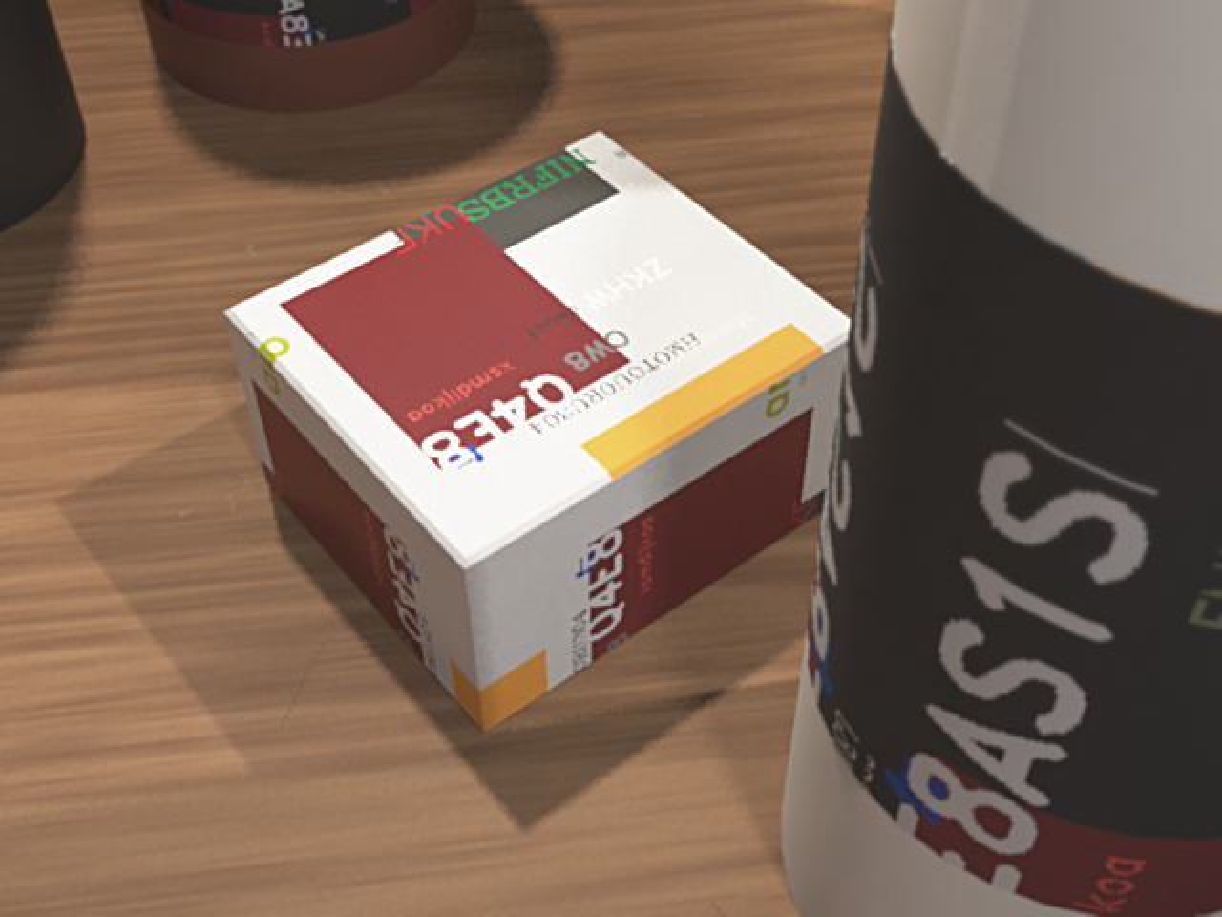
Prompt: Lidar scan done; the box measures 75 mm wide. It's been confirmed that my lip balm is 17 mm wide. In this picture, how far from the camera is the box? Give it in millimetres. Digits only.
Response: 200

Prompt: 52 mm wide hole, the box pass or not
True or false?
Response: False.

